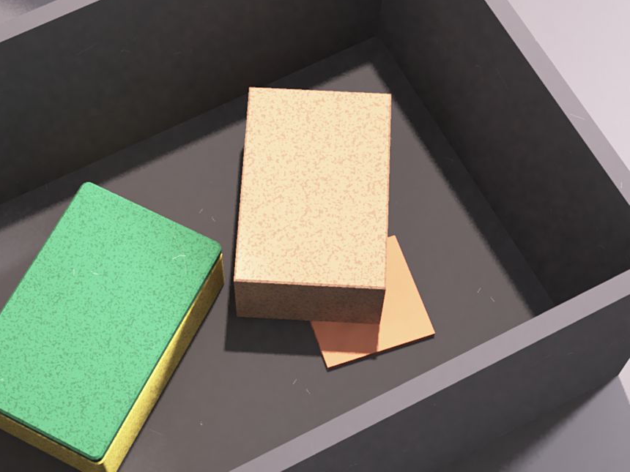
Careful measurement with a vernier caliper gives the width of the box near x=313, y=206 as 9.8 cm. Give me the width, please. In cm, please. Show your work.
Actual span: about 9.8 cm (from the question)
Answer: 9.8 cm
